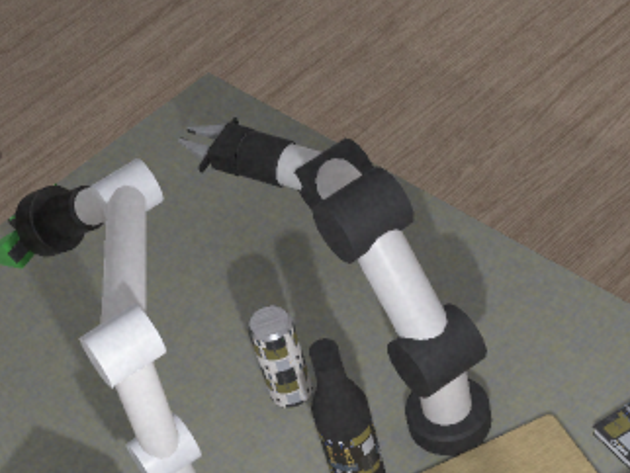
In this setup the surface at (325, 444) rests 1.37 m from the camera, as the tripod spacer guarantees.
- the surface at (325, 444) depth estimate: 1.37 m
